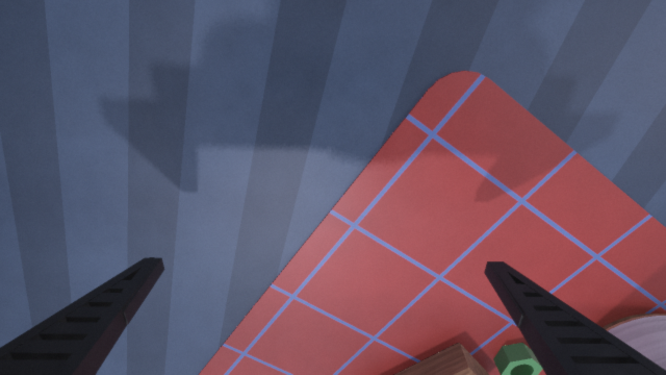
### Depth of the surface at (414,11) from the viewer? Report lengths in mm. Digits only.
99

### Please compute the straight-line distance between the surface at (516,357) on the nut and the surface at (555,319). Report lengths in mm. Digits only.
84

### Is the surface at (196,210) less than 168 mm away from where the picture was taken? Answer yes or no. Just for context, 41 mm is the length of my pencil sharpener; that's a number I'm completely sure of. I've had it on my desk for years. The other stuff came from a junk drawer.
yes

